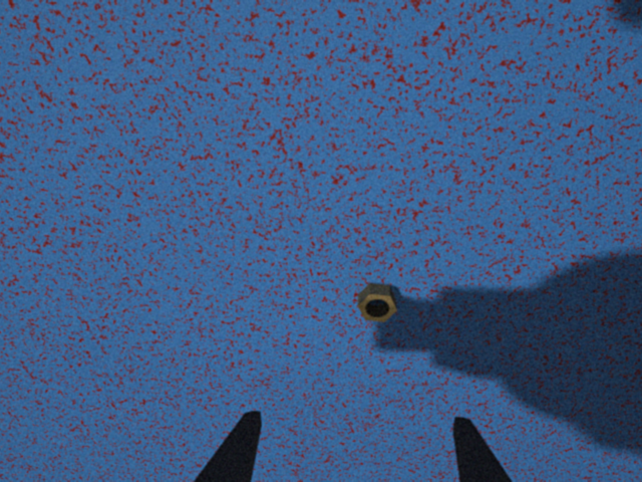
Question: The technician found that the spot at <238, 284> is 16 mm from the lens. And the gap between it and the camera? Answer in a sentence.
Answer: It looks closer to 16cm, so I'd double-check that 16 mm.

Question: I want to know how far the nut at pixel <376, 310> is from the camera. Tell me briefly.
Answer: Depth: 15.9cm.

